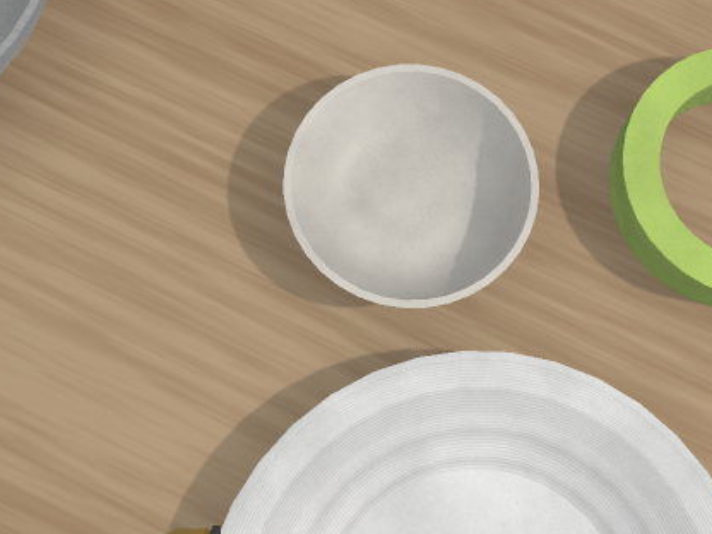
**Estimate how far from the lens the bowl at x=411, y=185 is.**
38.8 cm

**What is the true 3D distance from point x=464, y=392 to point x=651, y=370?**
7.8 cm

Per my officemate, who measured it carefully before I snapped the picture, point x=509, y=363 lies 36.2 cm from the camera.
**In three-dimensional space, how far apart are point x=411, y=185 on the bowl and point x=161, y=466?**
14.8 cm

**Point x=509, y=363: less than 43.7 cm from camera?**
yes

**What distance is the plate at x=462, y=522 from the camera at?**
36.6 cm

